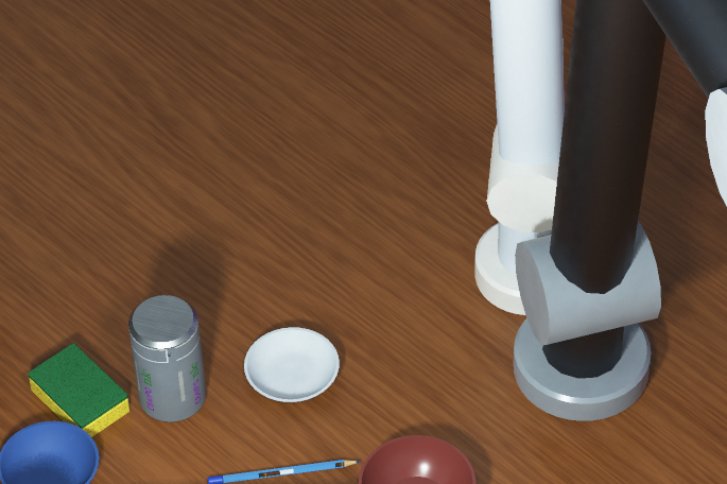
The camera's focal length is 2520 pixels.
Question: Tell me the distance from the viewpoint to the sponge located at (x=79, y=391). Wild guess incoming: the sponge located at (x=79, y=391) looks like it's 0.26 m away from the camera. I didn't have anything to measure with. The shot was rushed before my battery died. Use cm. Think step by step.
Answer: Physical size ≈ 9.2 cm
Opposite edges: (46, 361), (112, 423)
Size in the image = √((112 − 46)² + (423 − 361)²) = 91 px
Distance = focal length × physical size / size in the image = 2520 × 9.2 / 91 = 254.8 cm
